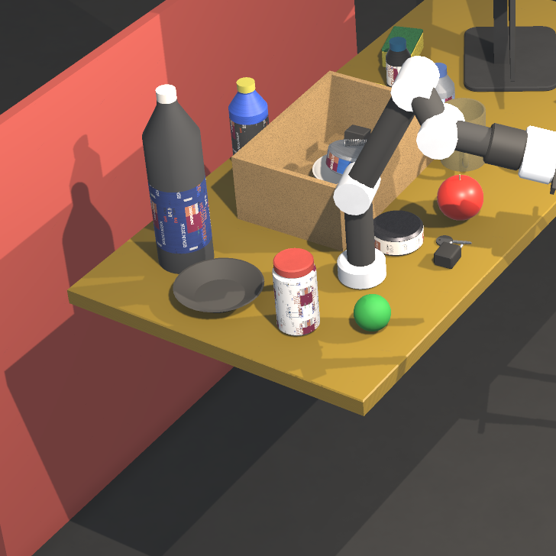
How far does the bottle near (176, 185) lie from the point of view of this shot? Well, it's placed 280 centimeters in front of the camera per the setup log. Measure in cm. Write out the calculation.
Depth ≈ 280.0 cm (your figure)
No estimate is needed, so the answer is 280.0 cm.
